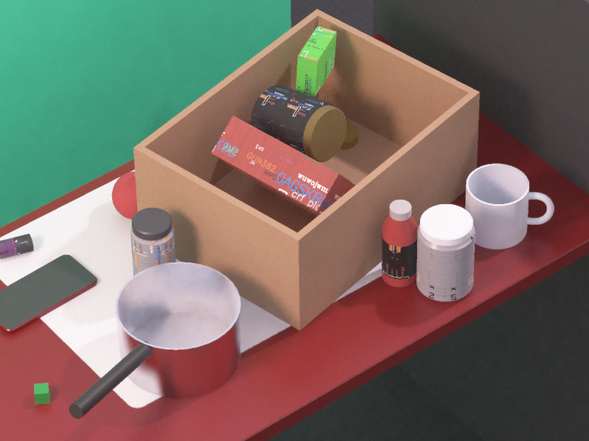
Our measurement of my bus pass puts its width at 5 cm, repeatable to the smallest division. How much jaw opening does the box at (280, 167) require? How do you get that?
Depth: about 414.7 cm
Endpoints: (271, 191), (294, 149)
Size in pixels = sqrt((294 - 271)^2 + (191 - 149)^2) = 48 px
Focal length: about 2980 px
Physical size = depth * size in pixels / focal length = 414.7 * 48 / 2980 = 6.7 cm
